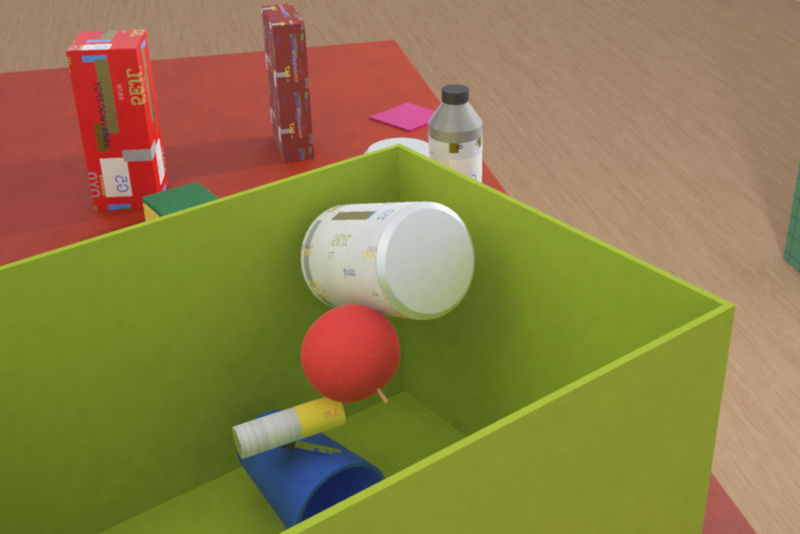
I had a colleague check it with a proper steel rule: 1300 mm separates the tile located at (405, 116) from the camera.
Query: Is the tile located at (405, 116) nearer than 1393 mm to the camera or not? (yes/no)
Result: Yes.
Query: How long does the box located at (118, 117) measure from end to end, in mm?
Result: Approximately 178 mm.
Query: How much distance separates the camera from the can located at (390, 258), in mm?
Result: Approximately 586 mm.
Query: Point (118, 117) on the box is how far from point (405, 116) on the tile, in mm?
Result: Approximately 383 mm.
